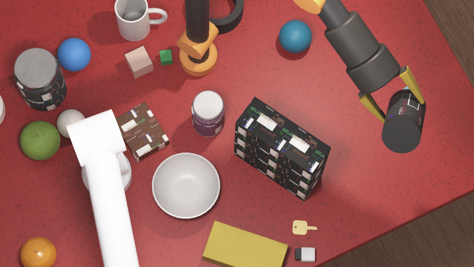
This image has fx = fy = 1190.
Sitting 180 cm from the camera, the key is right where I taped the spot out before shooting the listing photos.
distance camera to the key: 180 cm.
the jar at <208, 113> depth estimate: 176 cm.
